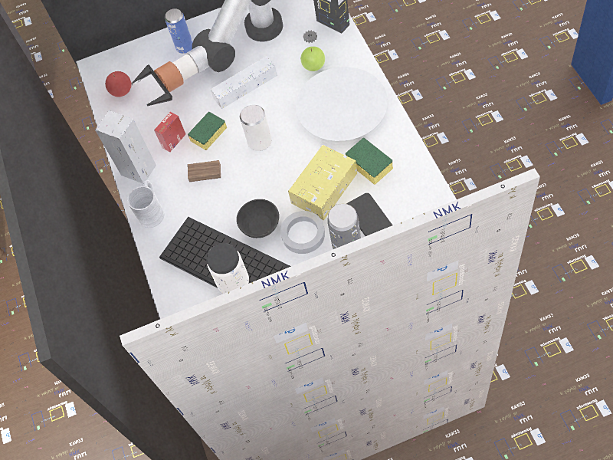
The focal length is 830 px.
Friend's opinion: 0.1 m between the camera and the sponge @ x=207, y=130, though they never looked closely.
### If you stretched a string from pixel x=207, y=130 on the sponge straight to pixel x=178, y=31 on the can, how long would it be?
As the crow flies, pixel x=207, y=130 on the sponge to pixel x=178, y=31 on the can is 0.32 m.

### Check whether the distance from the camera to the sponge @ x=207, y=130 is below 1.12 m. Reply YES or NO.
NO

